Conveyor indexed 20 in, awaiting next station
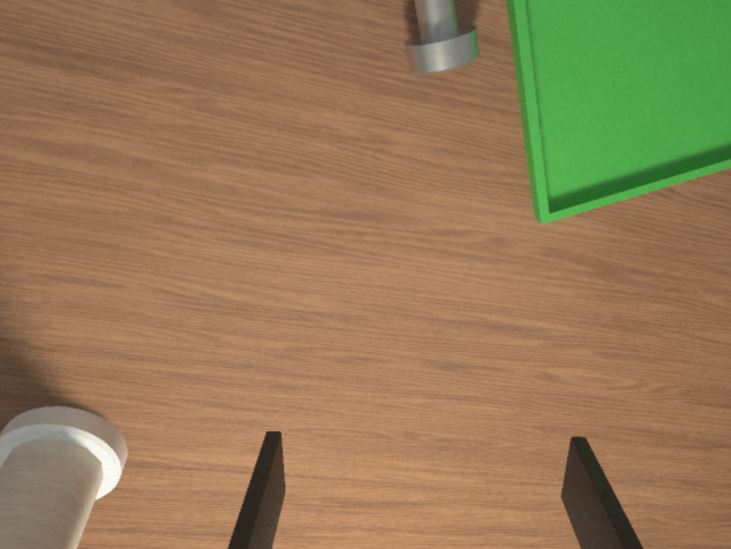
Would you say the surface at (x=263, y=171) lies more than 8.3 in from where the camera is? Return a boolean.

True

